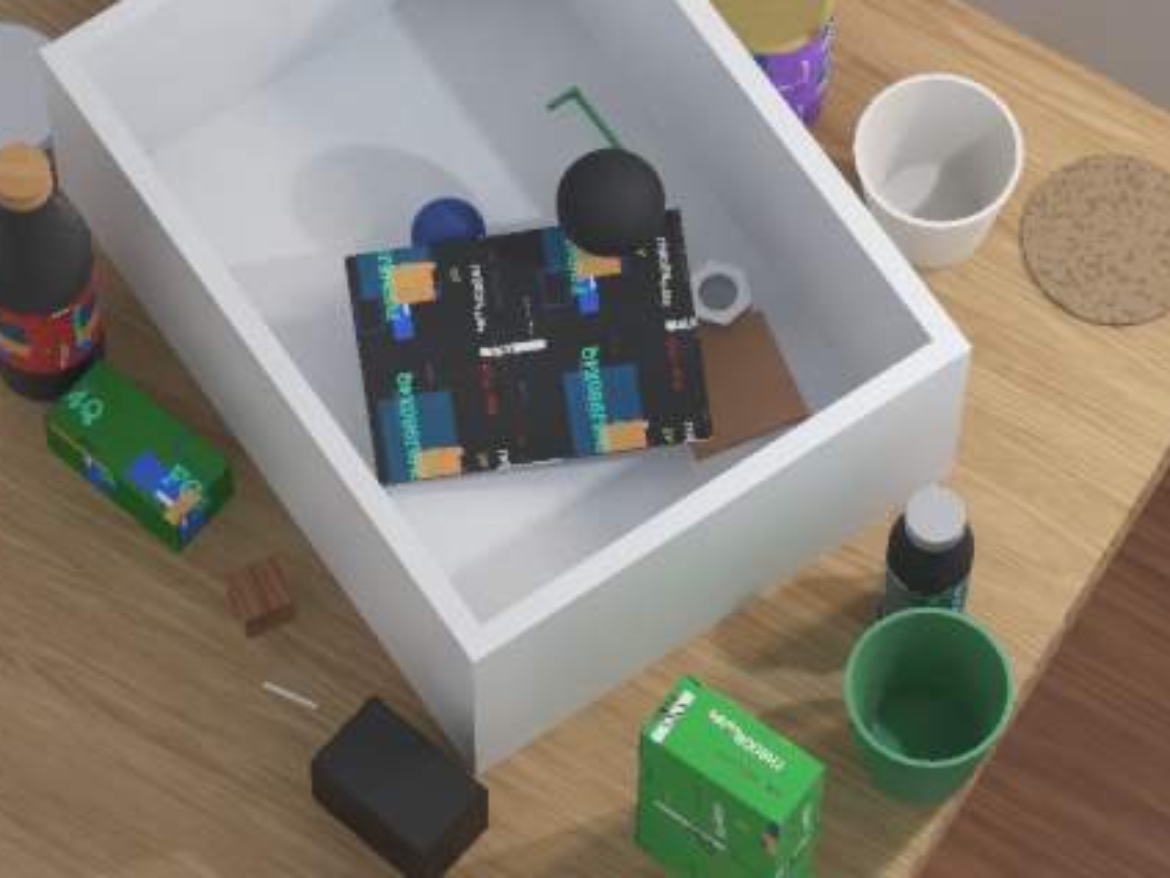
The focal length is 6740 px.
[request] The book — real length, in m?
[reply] 0.18 m
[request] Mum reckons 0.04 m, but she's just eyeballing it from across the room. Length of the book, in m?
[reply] 0.18 m
